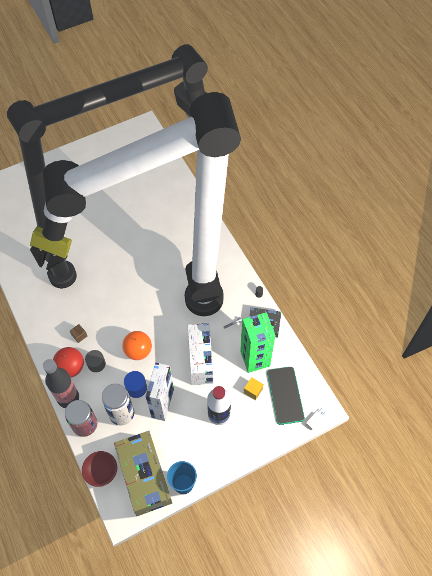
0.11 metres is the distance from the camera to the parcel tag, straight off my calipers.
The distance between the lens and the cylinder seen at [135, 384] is 1.79 metres.
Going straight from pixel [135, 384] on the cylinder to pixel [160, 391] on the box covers 0.16 metres.
